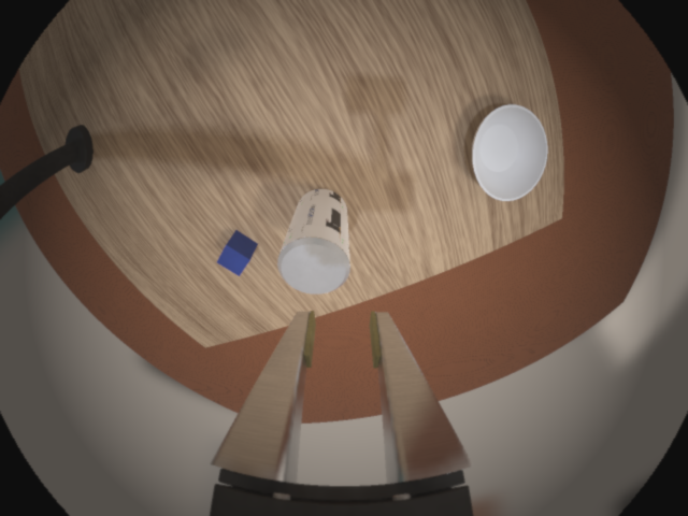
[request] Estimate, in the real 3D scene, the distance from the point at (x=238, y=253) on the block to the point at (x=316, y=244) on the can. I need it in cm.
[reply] 15.9 cm
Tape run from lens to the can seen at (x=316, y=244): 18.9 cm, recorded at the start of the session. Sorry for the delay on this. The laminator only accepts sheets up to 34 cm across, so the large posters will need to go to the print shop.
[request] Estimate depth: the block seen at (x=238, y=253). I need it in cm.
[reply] 29.4 cm
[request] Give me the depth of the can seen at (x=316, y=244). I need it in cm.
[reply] 18.9 cm
